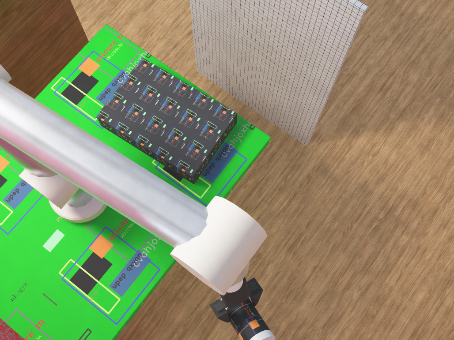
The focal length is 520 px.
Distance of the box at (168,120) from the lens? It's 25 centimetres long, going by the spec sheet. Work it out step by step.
Physical size: about 25.0 cm (as stated)
Edges: (118, 87), (217, 150)
Apparent size = sqrt((217 - 118)^2 + (150 - 87)^2) = 117 px
Distance from the camera = focal length * physical size / apparent size = 520 * 25.0 / 117 = 111.1 cm
